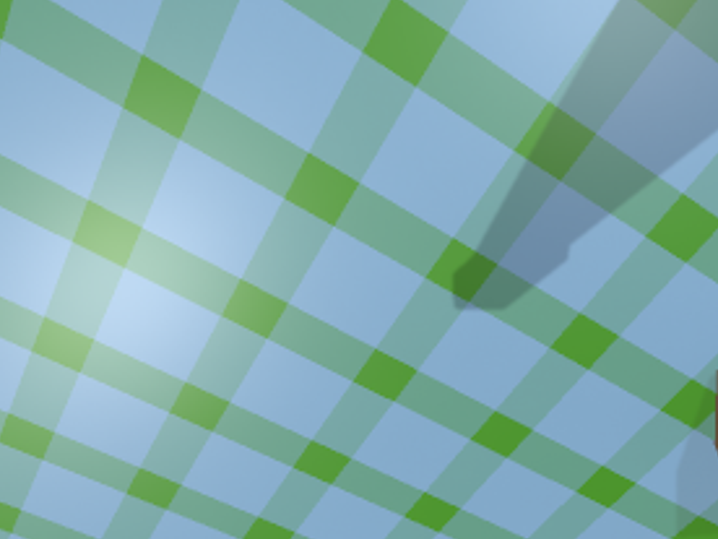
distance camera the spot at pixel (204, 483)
5.7 in
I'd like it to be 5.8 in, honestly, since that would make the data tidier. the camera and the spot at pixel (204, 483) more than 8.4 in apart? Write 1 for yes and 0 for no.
0
